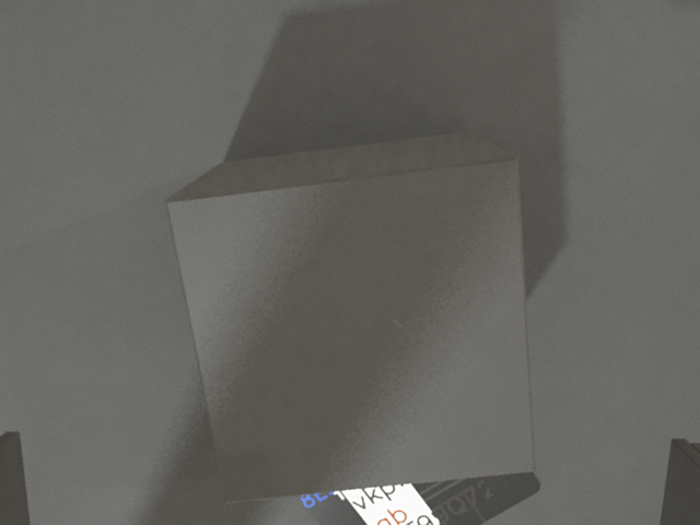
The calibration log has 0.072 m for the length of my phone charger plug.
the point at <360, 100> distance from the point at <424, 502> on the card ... 0.165 m.
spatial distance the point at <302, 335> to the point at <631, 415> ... 0.16 m.
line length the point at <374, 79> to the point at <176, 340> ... 0.124 m.
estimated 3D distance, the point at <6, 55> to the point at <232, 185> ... 0.116 m.
